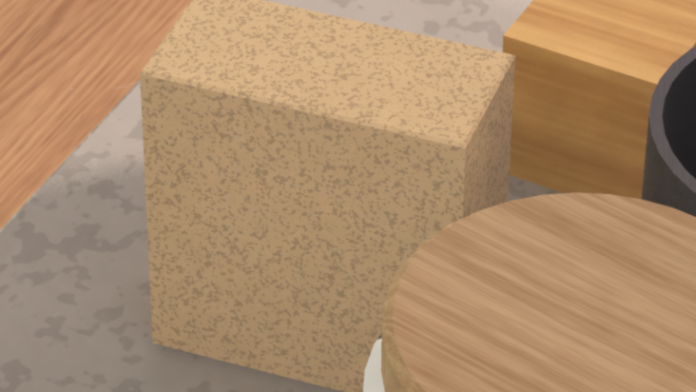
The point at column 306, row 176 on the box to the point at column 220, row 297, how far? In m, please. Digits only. 0.05
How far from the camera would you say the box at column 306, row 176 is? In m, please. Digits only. 0.688
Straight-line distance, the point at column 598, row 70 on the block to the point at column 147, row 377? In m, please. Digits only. 0.141
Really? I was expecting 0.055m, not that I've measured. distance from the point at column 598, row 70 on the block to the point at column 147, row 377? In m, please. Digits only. 0.141
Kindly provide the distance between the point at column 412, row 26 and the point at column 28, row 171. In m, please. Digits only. 0.973
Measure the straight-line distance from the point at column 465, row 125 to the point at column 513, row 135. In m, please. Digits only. 0.116
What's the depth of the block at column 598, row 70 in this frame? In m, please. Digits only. 0.759
